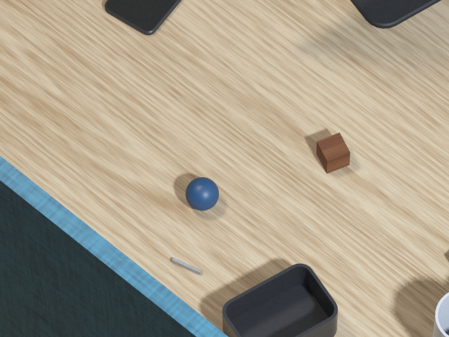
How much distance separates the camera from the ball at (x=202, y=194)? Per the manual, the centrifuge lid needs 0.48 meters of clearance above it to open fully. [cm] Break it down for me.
Physical size ≈ 3.9 cm
Endpoints: (185, 193), (218, 193)
Size in the image = 218 - 185 = 33 px
Focal length ≈ 2870 px
Depth = focal length * physical size / size in the image = 2870 * 3.9 / 33 = 339.2 cm
